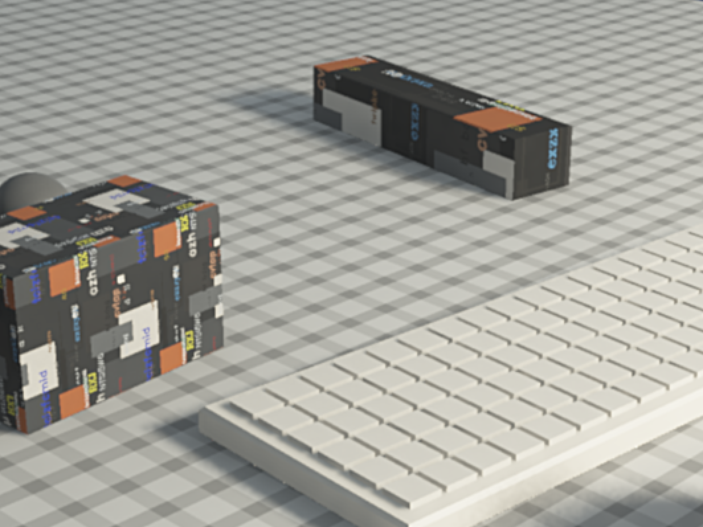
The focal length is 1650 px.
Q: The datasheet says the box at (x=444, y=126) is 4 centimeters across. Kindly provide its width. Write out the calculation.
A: True span ≈ 4.0 cm (your figure)
There's nothing to calculate: the width is 4.0 cm.
